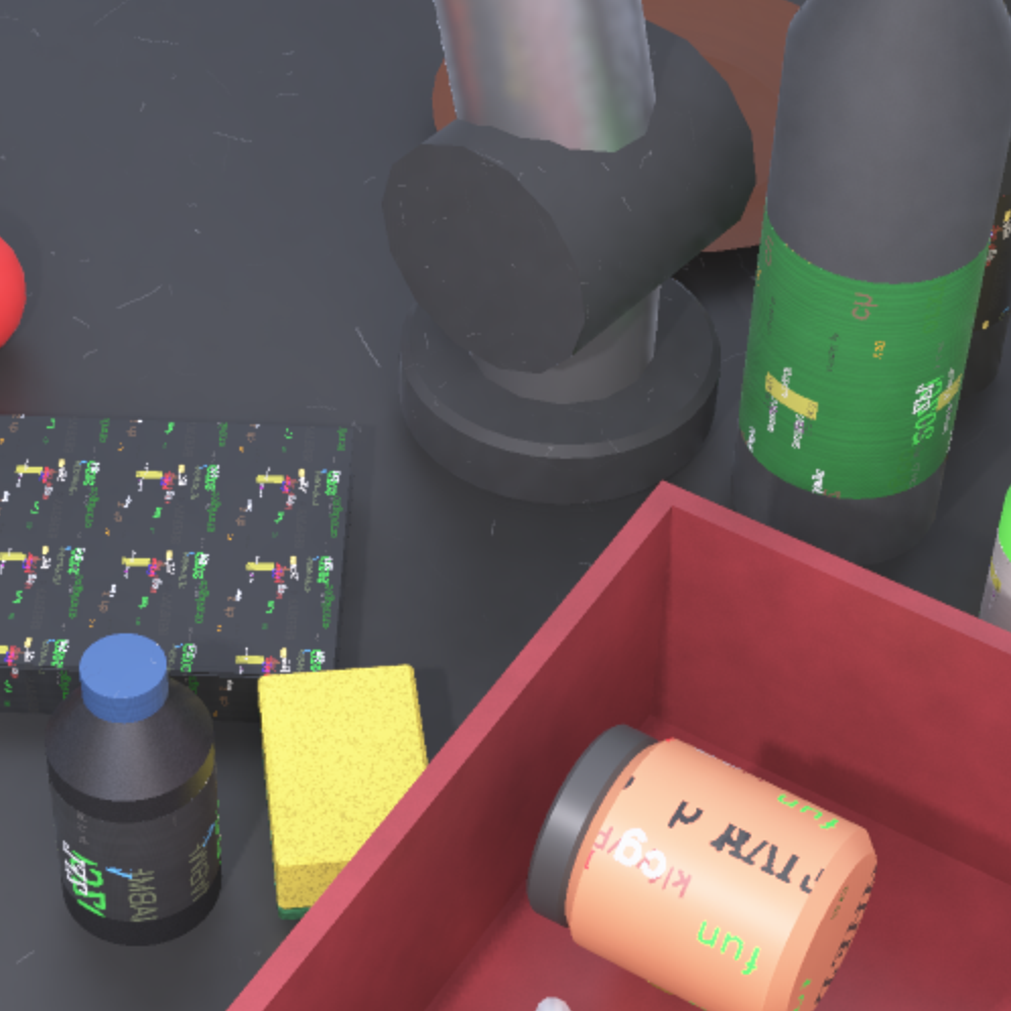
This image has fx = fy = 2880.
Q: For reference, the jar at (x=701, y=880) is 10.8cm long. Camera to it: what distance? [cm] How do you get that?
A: True size ≈ 10.8 cm (your figure)
Edge pixels: (552, 803), (845, 949)
Apparent size = √((845 - 552)² + (949 - 803)²) = 327 px
Distance = focal length · true size / apparent size = 2880 · 10.8 / 327 = 95.1 cm
